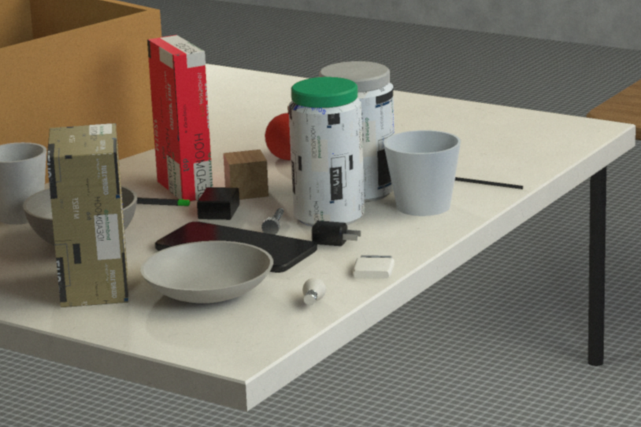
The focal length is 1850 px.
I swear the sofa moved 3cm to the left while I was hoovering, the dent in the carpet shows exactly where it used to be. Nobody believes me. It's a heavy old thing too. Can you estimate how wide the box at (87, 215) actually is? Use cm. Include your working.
Distance from the camera: about 176.9 cm
Edge pixels: (52, 218), (122, 212)
Apparent size = sqrt((122 - 52)^2 + (218 - 212)^2) = 70 px
Physical size = distance from the camera * apparent size / focal length = 176.9 * 70 / 1850 = 6.7 cm
